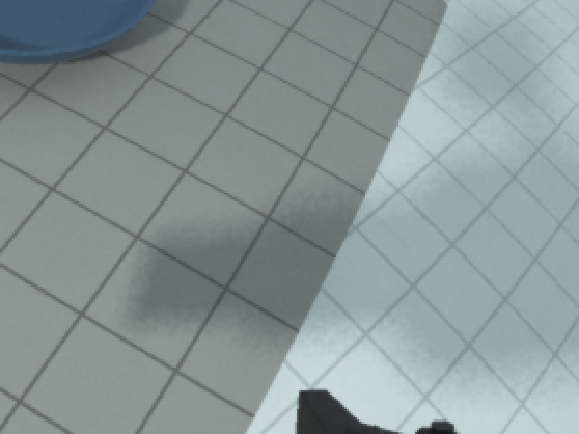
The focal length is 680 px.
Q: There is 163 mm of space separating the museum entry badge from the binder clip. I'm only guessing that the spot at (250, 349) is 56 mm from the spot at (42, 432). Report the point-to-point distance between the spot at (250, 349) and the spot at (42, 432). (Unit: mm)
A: Somewhere around 87 mm.
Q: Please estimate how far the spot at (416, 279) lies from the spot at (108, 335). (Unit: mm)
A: Somewhere around 143 mm.
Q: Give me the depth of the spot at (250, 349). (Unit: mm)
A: That's 262 mm.
